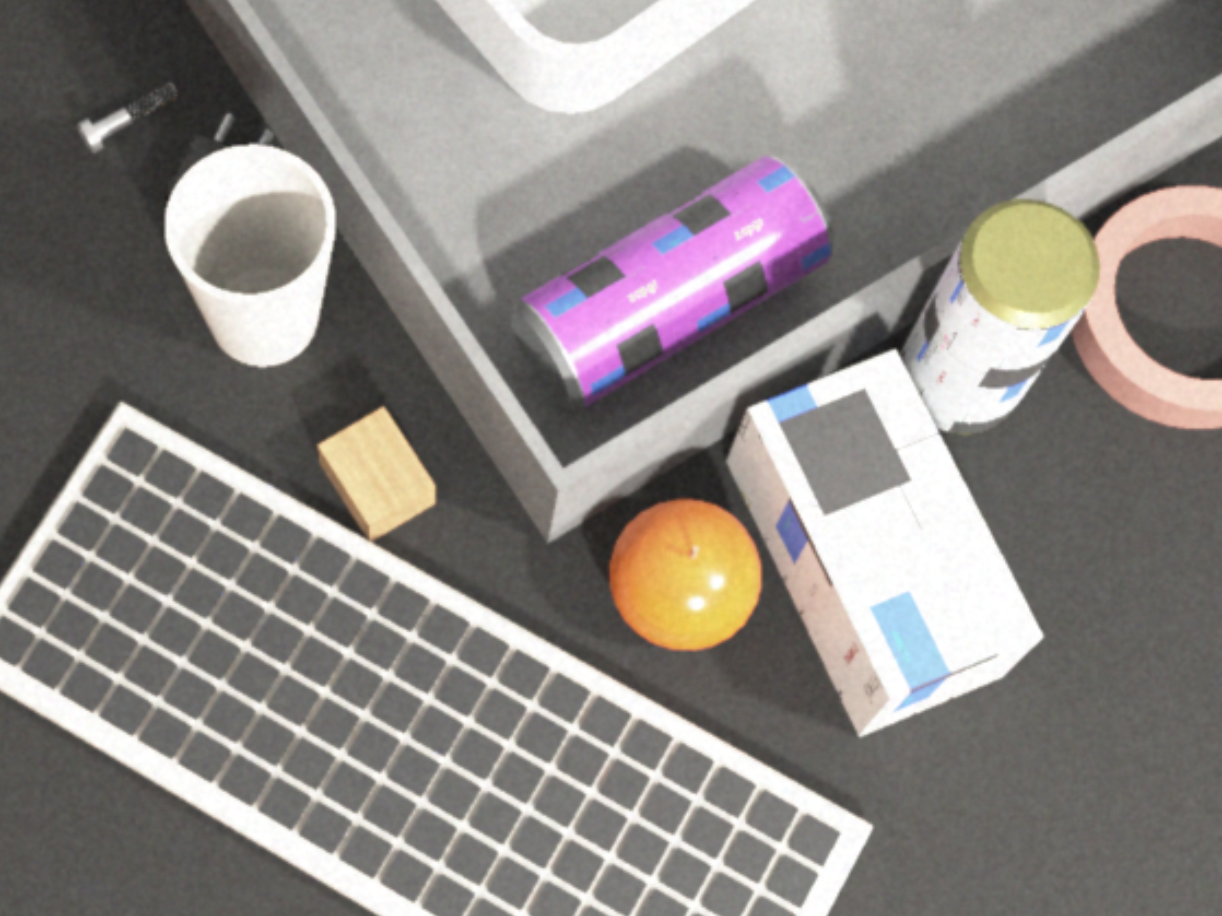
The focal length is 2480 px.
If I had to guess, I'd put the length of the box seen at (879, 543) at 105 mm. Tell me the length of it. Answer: 135 mm.
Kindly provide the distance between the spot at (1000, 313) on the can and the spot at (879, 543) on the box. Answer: 102 mm.
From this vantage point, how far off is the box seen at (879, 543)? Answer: 970 mm.
